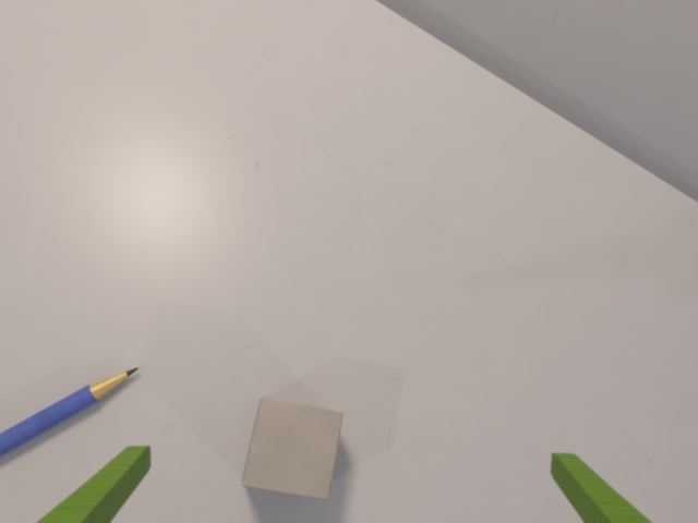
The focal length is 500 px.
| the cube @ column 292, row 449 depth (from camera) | 217mm |
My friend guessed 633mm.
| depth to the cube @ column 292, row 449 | 217mm |
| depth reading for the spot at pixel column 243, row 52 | 319mm |
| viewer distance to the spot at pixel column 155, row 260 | 267mm |
